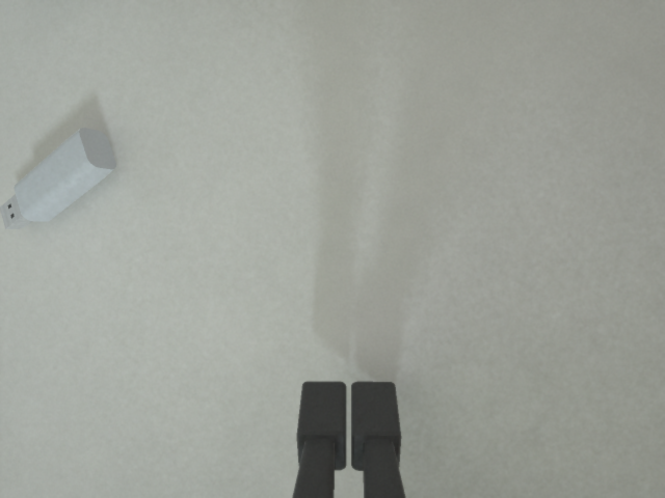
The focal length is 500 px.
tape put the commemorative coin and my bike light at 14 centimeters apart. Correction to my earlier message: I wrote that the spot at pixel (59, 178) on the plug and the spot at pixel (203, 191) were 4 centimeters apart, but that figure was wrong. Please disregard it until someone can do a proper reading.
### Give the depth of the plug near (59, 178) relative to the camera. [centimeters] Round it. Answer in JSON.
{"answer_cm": 15}

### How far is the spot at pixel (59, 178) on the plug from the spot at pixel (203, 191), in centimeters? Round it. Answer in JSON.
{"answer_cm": 5}

